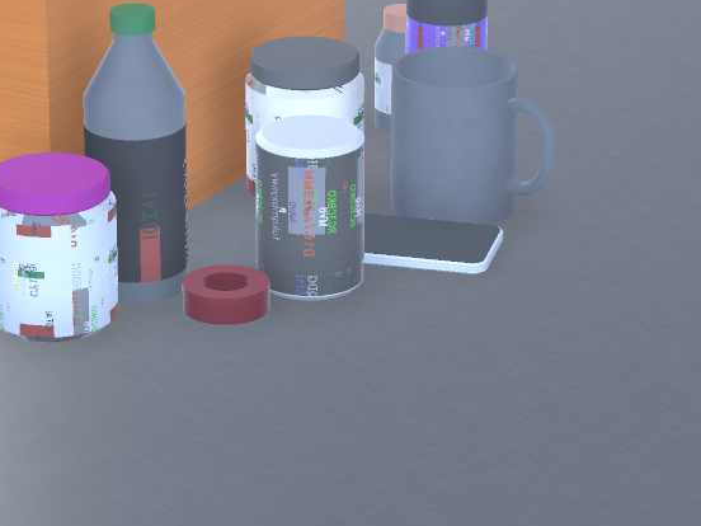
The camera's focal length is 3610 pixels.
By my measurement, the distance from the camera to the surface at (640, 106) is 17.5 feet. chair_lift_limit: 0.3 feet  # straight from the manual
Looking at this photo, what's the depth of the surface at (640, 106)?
17.5 feet
